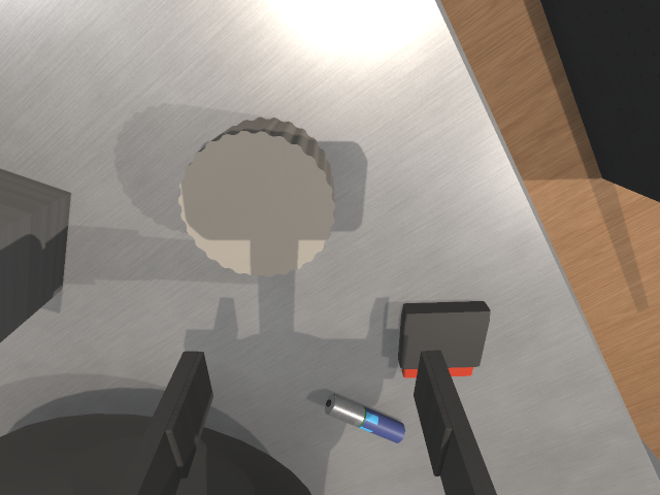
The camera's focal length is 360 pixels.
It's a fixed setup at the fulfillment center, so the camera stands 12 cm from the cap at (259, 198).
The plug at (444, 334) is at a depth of 17.7 cm.
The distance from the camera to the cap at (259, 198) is 12 cm.
